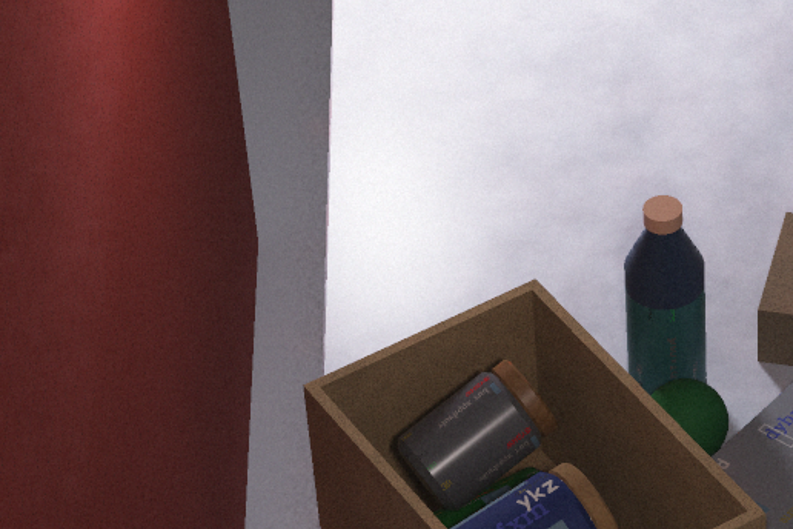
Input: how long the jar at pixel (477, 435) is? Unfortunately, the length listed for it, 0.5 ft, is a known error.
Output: 0.3 ft.
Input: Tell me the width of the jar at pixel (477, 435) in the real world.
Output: 0.2 ft.
